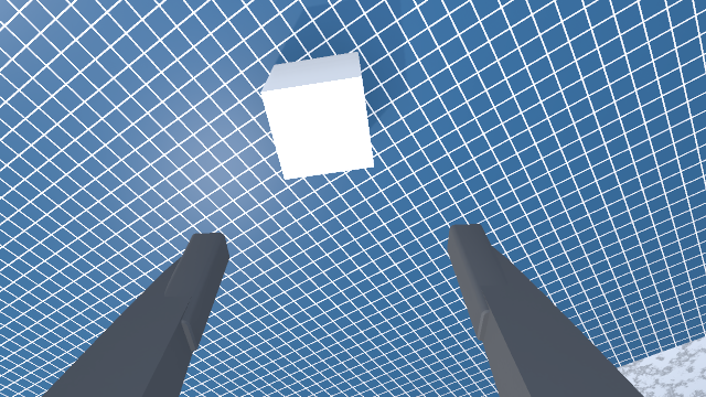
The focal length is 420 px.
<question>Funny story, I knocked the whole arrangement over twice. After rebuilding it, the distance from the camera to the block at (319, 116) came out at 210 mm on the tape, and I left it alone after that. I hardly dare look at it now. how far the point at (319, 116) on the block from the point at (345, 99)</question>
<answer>16 mm</answer>
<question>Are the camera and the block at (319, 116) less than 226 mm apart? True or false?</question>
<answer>true</answer>
